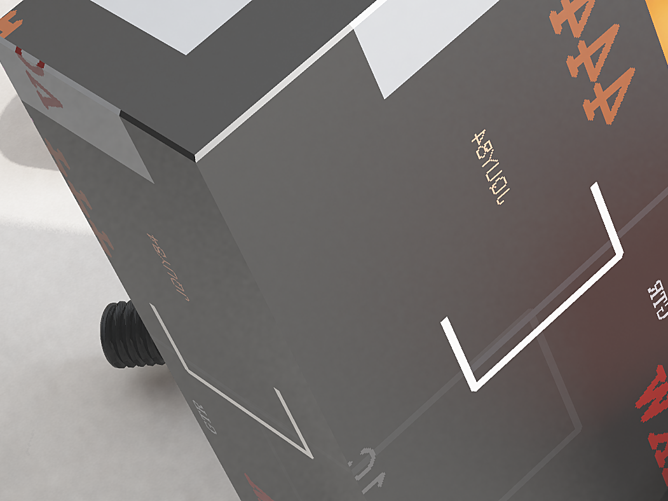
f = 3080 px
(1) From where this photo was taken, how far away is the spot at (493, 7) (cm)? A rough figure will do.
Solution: 55
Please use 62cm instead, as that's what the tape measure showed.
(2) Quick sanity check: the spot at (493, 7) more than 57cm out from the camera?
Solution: yes
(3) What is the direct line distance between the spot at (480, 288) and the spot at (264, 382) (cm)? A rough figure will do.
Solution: 5
